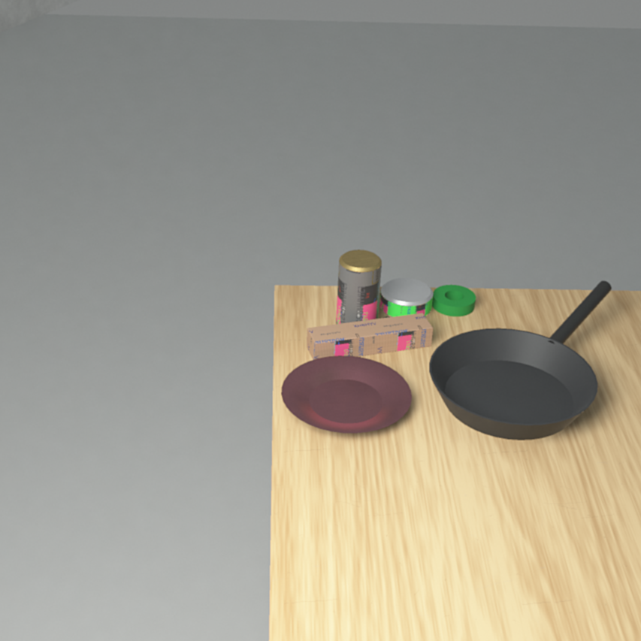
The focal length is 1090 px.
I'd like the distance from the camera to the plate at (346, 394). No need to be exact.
It's roughly 1.6 m from the lens.
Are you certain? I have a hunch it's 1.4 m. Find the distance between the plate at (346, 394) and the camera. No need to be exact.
Estimated at 1.6 m.
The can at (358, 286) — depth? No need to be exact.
1.7 m.
